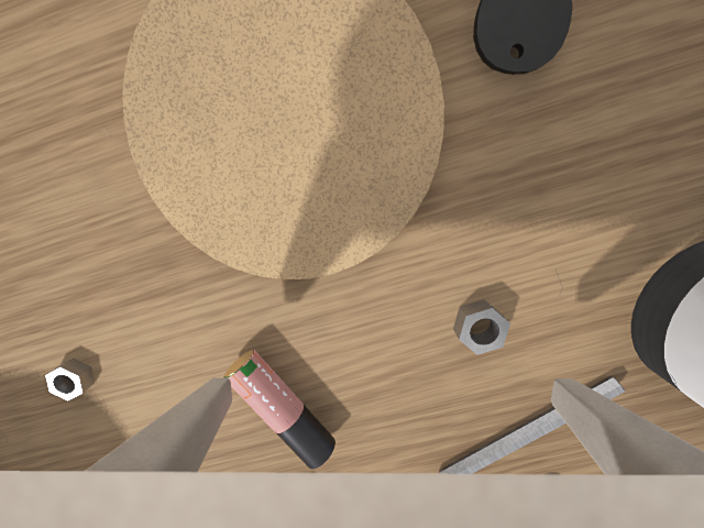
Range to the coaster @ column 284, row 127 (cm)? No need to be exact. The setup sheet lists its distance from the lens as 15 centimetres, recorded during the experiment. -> 15 centimetres
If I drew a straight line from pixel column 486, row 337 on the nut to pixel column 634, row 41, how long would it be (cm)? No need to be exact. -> 14 centimetres
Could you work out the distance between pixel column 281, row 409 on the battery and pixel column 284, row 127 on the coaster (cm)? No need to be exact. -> 13 centimetres
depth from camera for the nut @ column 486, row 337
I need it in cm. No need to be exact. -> 18 centimetres
